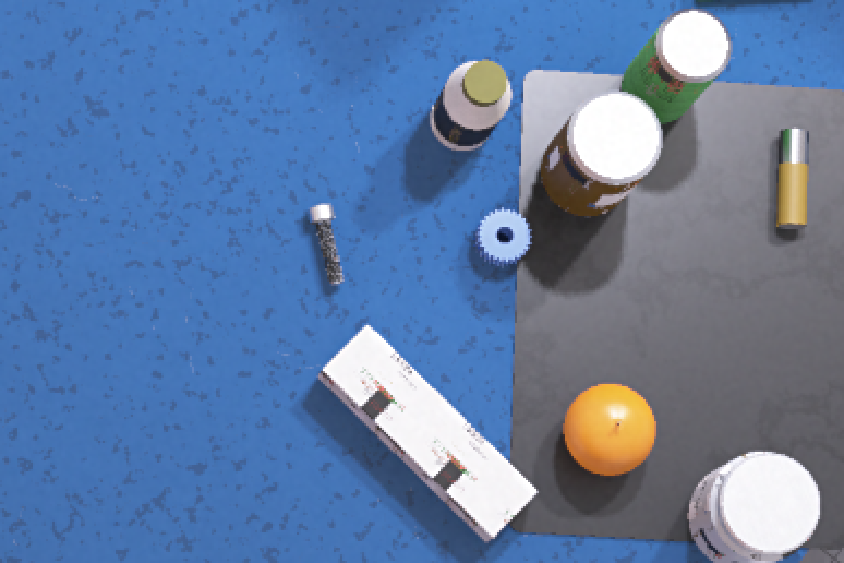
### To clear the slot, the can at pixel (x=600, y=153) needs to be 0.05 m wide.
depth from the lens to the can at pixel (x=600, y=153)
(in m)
About 2.26 m.

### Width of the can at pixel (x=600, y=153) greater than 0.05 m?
Yes.

